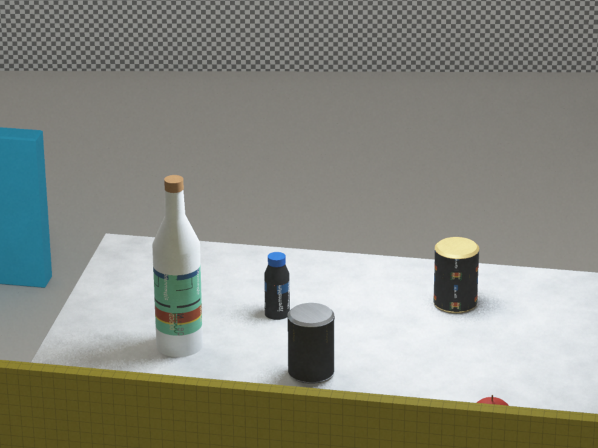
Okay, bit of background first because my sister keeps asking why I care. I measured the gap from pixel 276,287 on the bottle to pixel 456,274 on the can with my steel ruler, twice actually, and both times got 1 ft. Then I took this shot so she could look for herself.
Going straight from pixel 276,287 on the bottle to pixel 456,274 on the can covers 1 ft.
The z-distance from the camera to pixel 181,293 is 11.5 ft.
